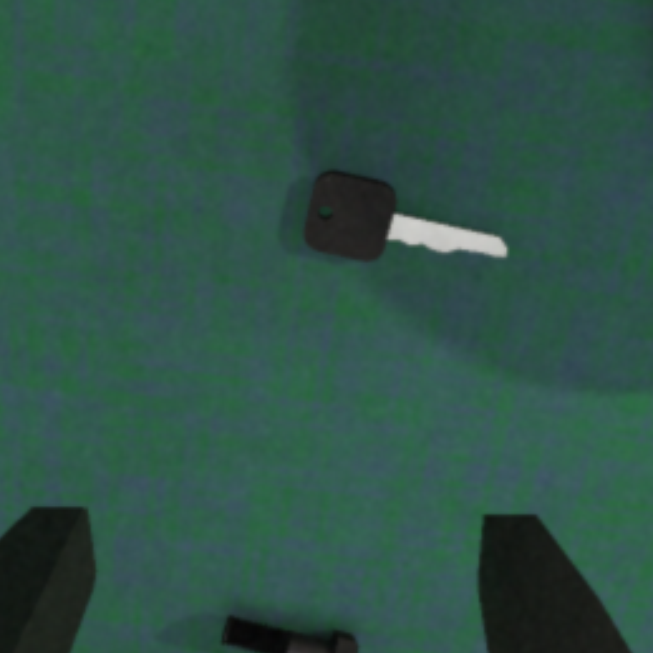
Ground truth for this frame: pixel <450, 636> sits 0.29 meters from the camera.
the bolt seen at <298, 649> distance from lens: 0.28 meters
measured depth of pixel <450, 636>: 0.29 meters
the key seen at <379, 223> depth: 0.22 meters
